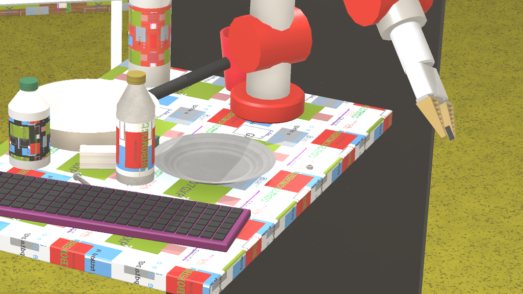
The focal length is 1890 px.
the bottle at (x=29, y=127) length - 0.5 ft.
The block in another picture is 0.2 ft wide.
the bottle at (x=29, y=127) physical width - 0.2 ft.
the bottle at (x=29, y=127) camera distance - 9.9 ft.
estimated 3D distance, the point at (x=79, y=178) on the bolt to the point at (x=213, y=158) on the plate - 0.8 ft.
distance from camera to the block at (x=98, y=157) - 10 ft.
